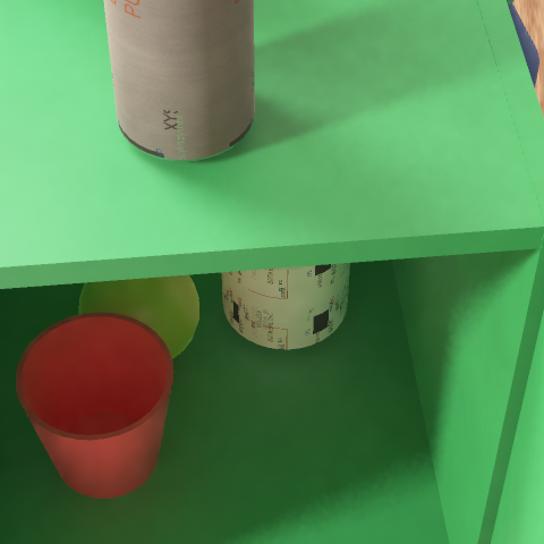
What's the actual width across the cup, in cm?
My estimate is 7.8 cm.
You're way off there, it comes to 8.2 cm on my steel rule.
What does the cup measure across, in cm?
From what you told me, 8.2 cm.
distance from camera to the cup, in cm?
That's 85.6 cm.
